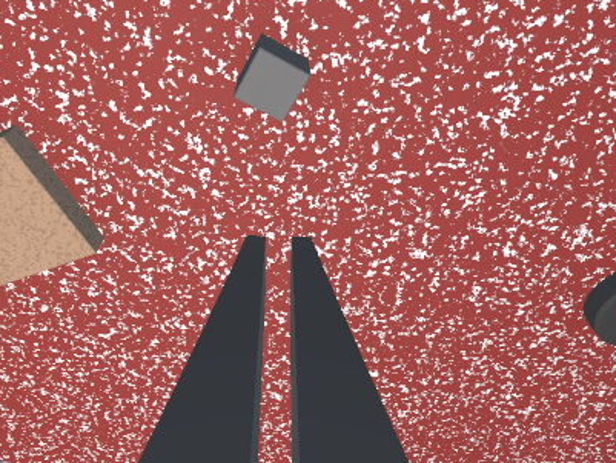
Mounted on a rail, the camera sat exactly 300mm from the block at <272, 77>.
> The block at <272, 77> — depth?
300mm
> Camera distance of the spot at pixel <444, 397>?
roughly 617mm
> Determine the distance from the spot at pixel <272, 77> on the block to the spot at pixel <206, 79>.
roughly 69mm
